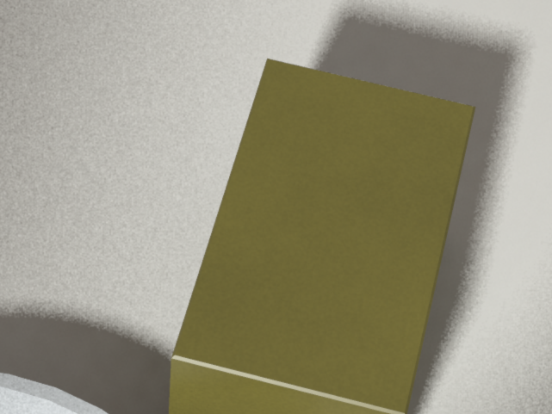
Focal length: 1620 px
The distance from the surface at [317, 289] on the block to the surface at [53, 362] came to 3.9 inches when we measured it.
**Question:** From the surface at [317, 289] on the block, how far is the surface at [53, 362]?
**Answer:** No need to estimate: it's 3.9 inches.

